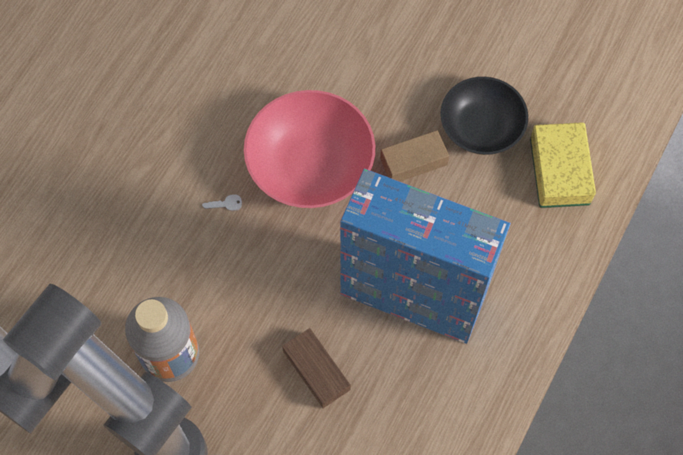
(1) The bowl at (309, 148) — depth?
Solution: 4.5 ft
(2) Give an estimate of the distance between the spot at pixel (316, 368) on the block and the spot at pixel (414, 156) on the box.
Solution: 0.9 ft
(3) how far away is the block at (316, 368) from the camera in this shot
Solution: 4.1 ft
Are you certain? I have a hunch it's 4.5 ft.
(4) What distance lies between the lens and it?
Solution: 4.1 ft
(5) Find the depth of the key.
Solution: 4.4 ft
